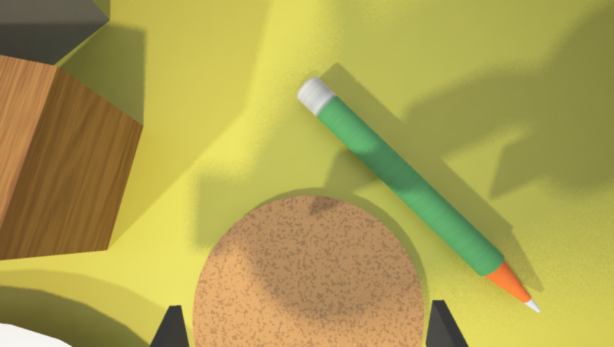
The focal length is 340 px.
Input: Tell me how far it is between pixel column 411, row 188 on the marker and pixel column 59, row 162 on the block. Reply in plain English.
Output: I'd say 137 millimetres.
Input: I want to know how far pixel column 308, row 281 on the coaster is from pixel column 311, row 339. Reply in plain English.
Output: Around 24 millimetres, point to point.
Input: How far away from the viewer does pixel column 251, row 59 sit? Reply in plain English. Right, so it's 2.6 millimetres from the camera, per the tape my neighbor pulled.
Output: I think there's been a mix-up: it looks like 175 millimetres, not 2.6 millimetres.
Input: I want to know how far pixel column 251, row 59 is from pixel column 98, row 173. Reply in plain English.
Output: roughly 89 millimetres
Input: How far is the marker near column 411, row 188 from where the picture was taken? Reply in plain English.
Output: 152 millimetres from the camera.
